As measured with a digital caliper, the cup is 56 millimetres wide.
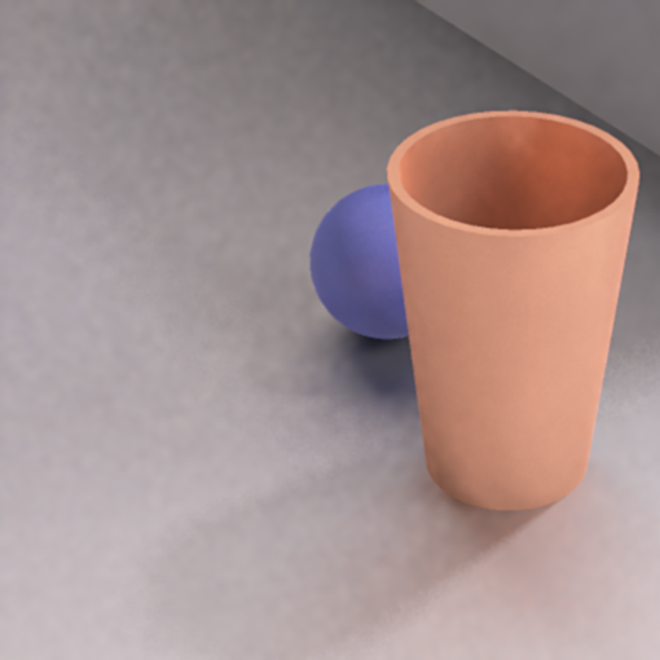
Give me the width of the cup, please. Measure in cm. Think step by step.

Real span = 5.6 cm (given)
No estimate is needed, so the answer is 5.6 cm.
